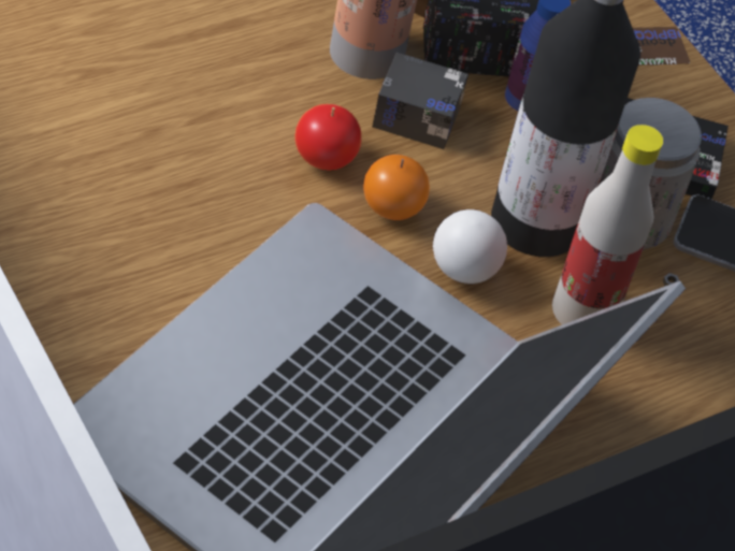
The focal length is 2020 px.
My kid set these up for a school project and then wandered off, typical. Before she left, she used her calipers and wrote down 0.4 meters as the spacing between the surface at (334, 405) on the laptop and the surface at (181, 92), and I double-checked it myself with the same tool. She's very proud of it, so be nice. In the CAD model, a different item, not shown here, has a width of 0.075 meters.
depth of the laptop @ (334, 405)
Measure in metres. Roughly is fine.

1.7

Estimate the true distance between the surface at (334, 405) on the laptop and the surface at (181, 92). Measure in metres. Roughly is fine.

0.4

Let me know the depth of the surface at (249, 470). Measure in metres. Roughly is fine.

1.7

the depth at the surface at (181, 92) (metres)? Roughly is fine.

2

